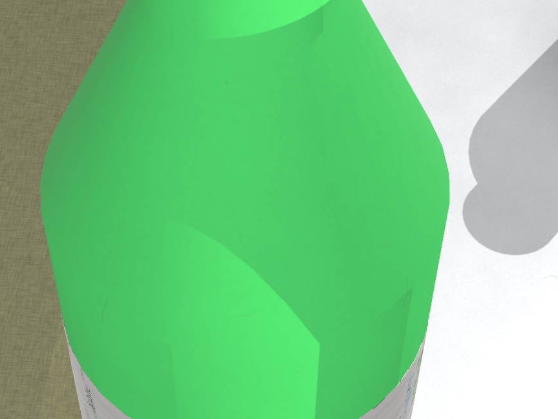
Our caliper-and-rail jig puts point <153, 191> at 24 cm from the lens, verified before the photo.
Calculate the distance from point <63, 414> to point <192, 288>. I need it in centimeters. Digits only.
124.5

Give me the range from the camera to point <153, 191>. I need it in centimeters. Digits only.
24

